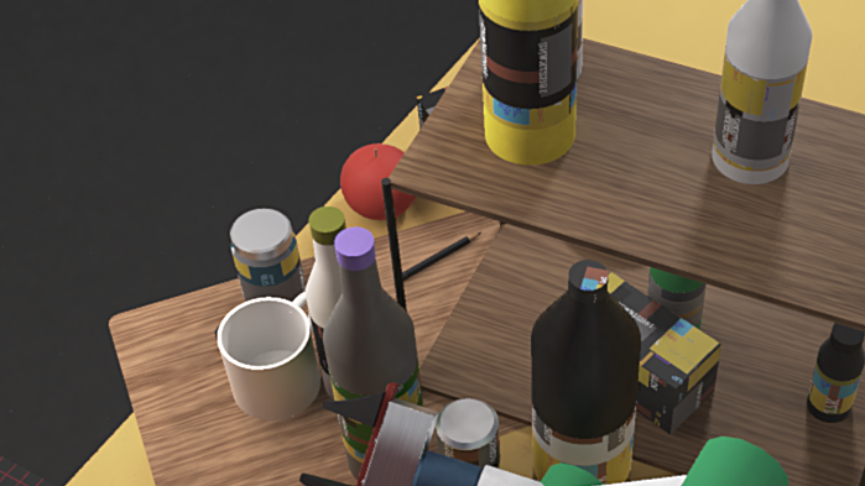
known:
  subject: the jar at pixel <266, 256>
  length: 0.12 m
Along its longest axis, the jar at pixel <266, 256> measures 0.12 m.
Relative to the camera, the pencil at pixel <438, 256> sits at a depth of 2.02 m.
